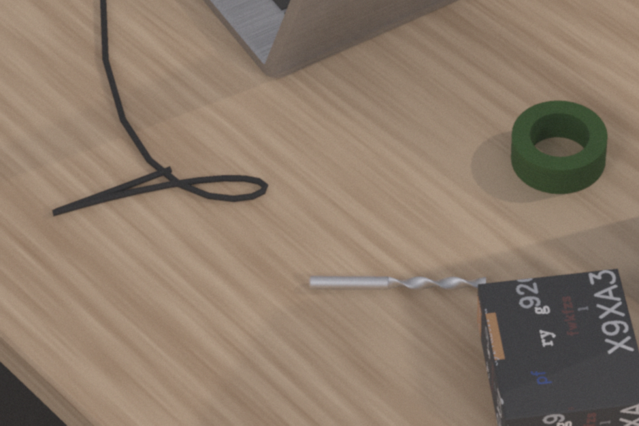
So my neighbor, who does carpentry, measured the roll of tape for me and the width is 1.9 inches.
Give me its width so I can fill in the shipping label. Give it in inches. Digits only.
1.9
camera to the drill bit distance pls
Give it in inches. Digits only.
43.3
